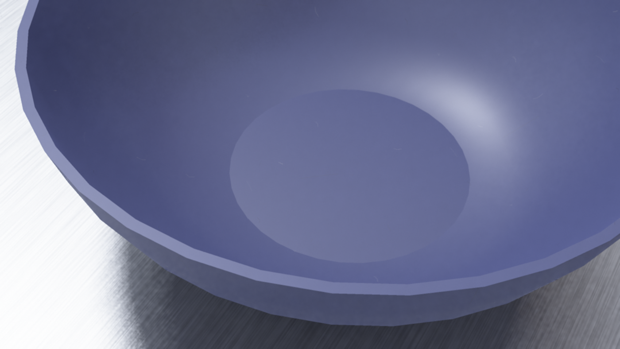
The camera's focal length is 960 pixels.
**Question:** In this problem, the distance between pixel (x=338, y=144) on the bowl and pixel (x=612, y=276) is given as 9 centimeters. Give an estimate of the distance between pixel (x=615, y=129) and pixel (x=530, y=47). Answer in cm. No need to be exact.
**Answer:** Approx. 5 centimeters.

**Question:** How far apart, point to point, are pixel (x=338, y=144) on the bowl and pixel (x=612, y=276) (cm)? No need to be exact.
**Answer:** 9 centimeters.

